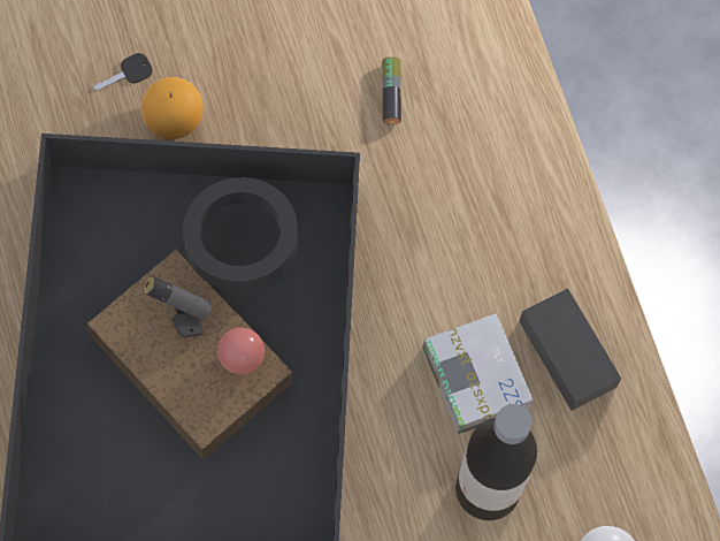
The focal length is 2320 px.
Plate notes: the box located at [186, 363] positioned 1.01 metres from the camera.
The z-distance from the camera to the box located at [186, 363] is 1.01 metres.
